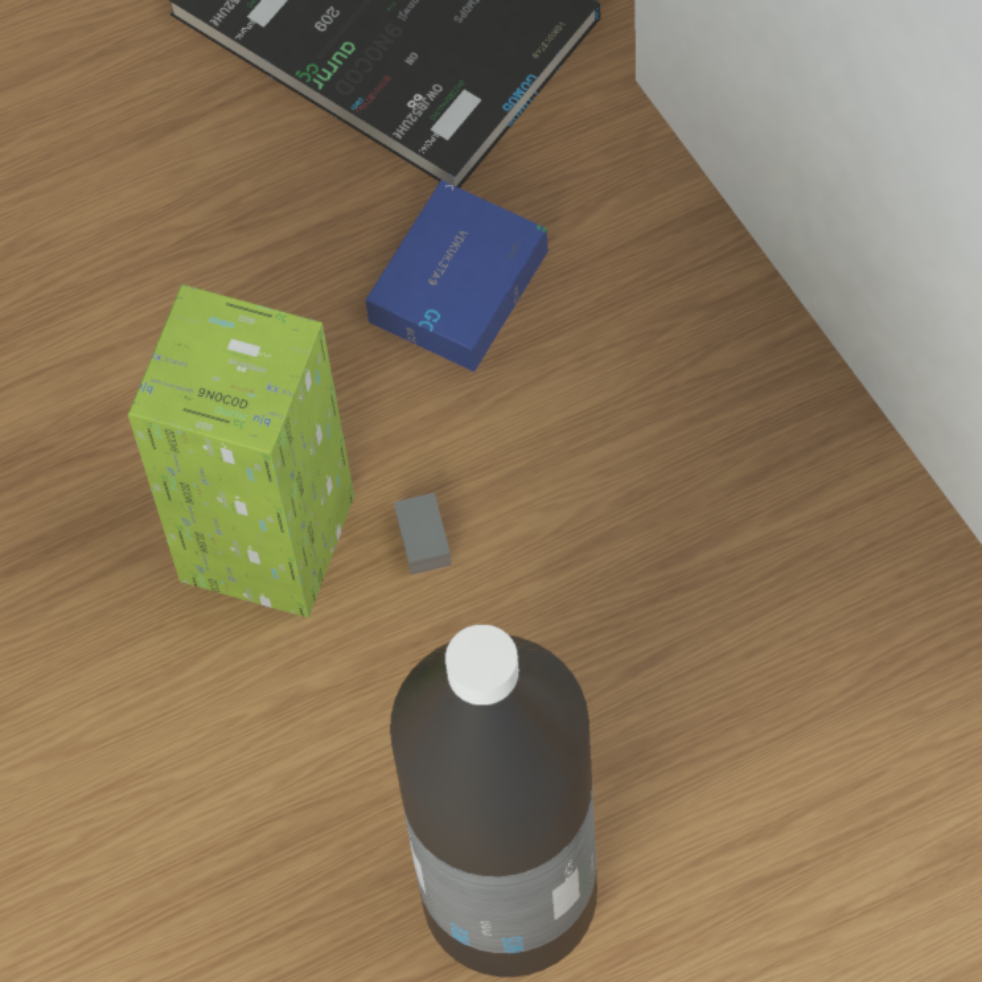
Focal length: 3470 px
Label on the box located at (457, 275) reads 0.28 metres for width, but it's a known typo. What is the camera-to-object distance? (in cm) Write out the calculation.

Physical span ≈ 7.0 cm
Endpoints: (402, 241), (512, 308)
Span in pixels = √((512 − 402)² + (308 − 241)²) = 129 px
Distance from the camera = focal length × physical span ÷ span in pixels = 3470 × 7.0 ÷ 129 = 188.3 cm
